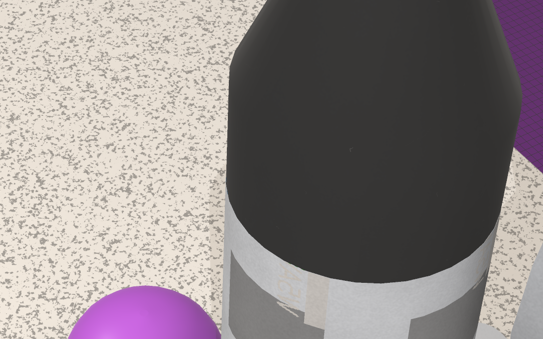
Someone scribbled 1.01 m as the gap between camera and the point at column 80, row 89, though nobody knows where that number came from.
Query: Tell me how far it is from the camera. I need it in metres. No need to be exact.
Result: about 0.67 m
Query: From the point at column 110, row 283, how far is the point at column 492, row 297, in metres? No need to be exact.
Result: about 0.15 m
